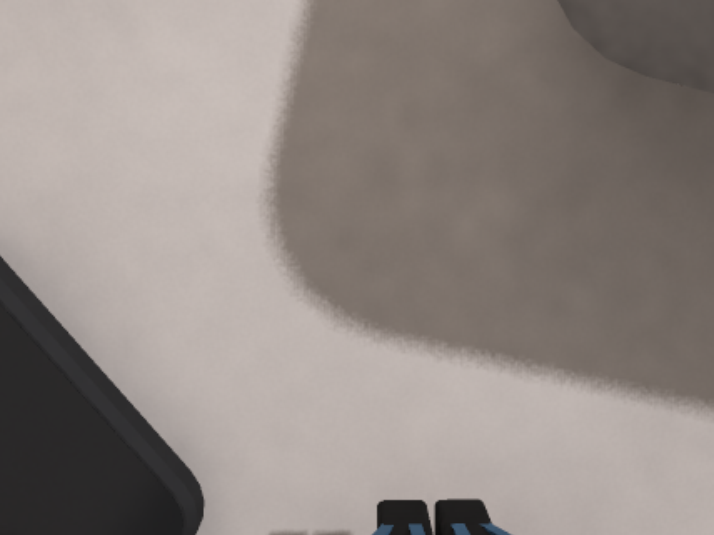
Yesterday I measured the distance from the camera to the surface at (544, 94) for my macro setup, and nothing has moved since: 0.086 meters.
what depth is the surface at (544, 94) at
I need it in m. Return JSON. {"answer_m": 0.086}
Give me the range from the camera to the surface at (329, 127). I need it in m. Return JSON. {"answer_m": 0.085}
